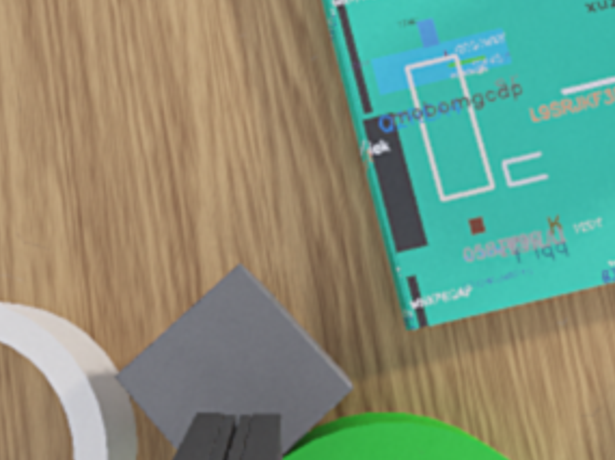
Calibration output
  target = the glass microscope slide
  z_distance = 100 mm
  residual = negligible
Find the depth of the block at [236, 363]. 134 mm
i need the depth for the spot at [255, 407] 132 mm
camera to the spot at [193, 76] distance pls 195 mm
